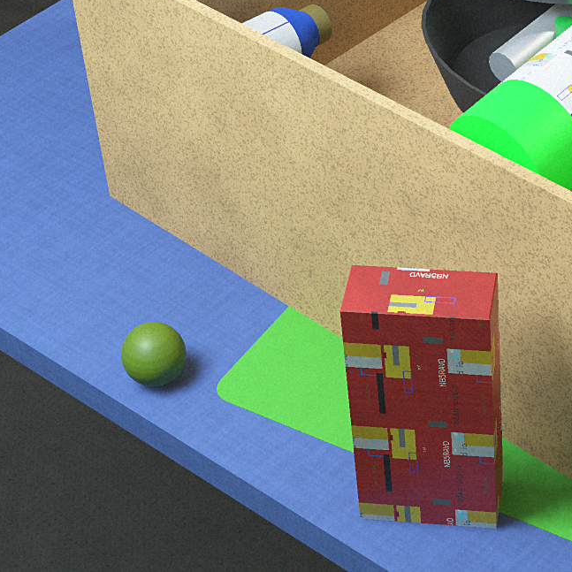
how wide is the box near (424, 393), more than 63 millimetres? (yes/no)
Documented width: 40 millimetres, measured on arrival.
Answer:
No
